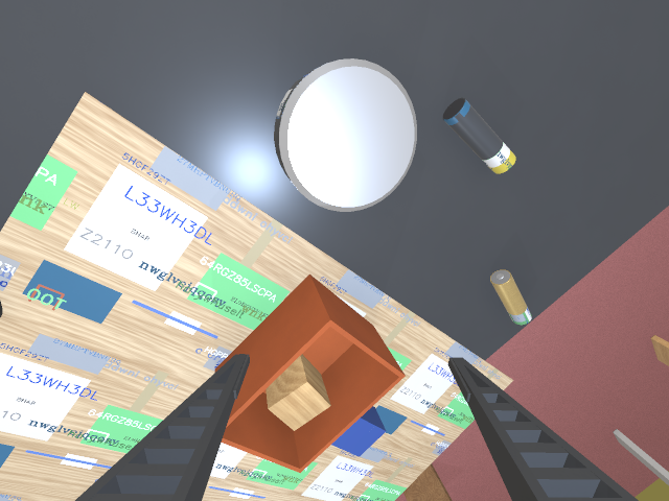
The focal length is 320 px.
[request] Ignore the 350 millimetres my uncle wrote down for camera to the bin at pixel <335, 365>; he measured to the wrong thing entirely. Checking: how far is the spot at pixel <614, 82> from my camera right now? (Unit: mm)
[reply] 259 millimeters.
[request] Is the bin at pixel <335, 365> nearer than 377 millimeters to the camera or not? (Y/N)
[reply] Y.
